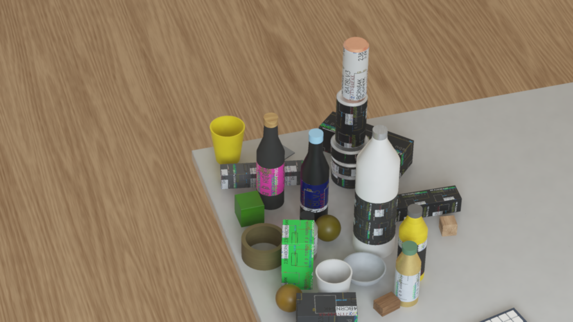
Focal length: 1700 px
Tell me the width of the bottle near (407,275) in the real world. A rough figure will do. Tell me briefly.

The width across the bottle near (407,275) works out to 5 centimetres.

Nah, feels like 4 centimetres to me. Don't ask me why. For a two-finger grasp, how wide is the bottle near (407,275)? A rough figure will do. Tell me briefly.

Width-wise, the bottle near (407,275) comes in at 5 centimetres.

